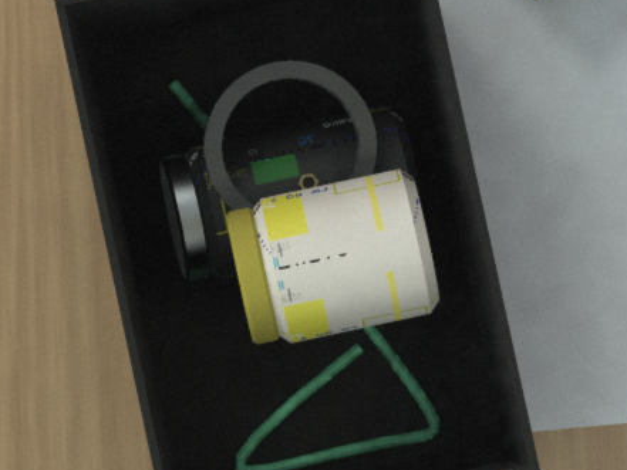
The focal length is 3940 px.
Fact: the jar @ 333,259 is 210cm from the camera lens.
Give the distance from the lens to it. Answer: 210cm
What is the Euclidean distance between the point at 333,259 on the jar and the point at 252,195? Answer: 11cm
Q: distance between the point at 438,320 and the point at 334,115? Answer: 16cm
